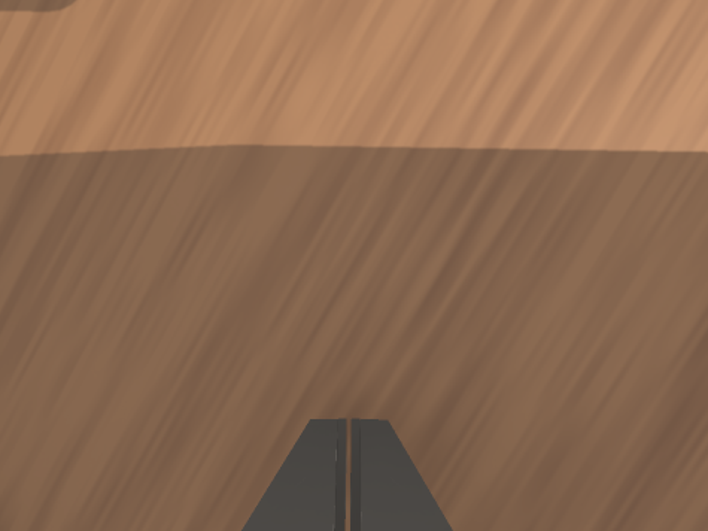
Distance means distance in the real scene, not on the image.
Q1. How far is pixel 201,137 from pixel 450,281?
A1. 5.1 cm.

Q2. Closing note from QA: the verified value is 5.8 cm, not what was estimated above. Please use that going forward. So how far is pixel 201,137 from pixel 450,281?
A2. 5.8 cm.

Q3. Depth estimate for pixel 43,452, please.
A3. 15.6 cm.

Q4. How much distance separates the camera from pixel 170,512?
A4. 15.2 cm.

